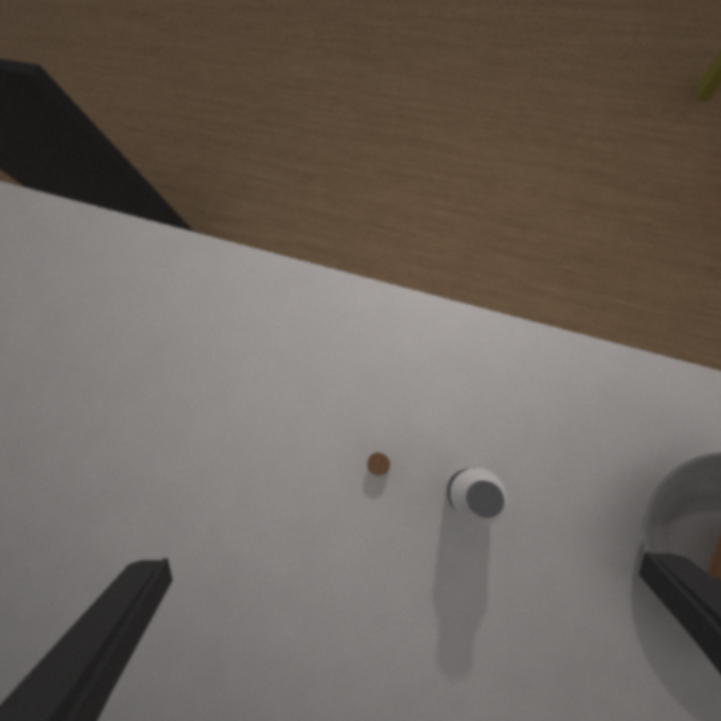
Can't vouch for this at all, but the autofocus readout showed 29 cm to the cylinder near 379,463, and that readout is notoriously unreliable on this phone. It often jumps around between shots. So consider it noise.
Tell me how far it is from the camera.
41.6 cm

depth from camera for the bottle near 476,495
31 cm

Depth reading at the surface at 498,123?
164.3 cm

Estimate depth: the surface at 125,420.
50.4 cm

